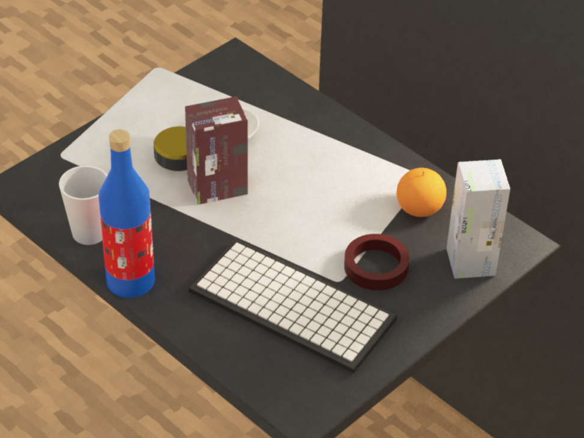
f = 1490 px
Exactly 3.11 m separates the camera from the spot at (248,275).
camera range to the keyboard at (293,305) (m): 3.05
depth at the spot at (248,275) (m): 3.11
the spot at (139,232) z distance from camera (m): 2.97
